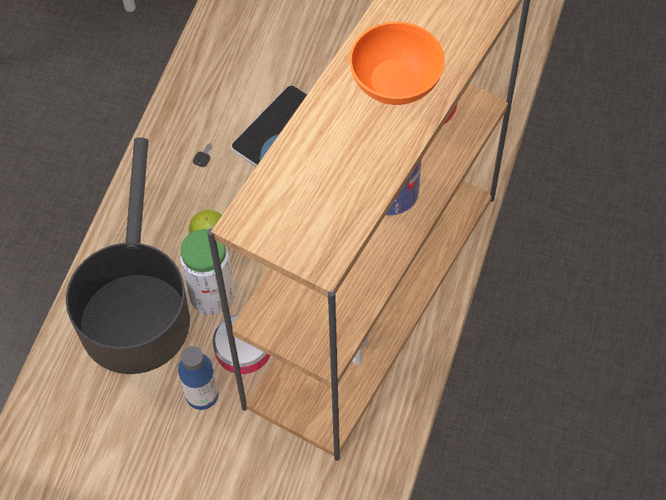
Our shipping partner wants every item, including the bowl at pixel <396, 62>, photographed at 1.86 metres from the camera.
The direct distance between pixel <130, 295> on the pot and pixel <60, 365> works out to 0.15 metres.
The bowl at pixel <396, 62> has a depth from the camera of 1.56 metres.
